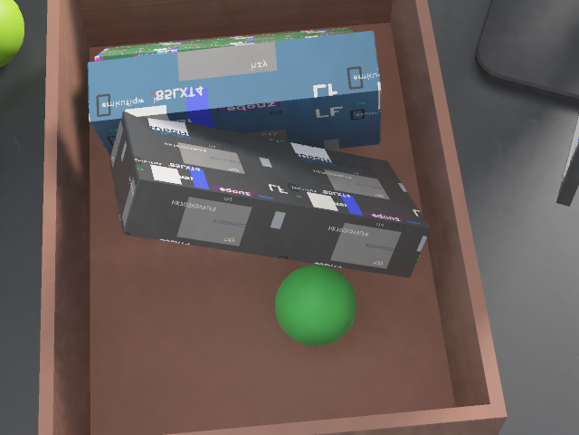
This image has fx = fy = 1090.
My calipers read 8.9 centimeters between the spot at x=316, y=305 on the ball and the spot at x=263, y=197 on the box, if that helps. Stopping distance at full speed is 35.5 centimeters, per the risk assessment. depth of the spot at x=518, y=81 The camera is 67.9 centimeters from the spot at x=518, y=81.
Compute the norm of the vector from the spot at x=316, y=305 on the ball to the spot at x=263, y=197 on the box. It's 8.9 centimeters.
